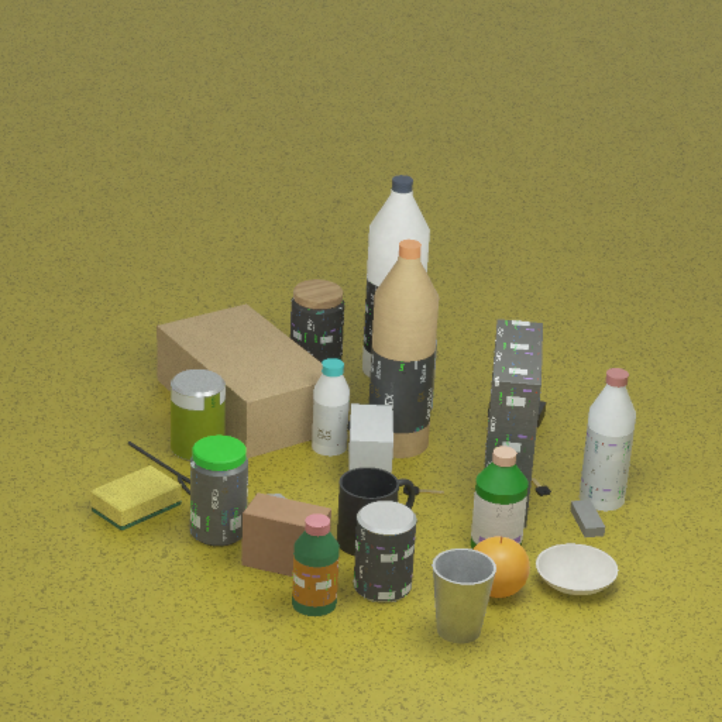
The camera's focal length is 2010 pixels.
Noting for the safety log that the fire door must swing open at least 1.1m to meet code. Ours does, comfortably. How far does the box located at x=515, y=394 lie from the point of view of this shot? Roughly 2.6m.
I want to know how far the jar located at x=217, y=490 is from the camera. Roughly 2.56m.
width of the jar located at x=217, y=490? Roughly 0.07m.
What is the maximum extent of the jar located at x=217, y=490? Roughly 0.14m.
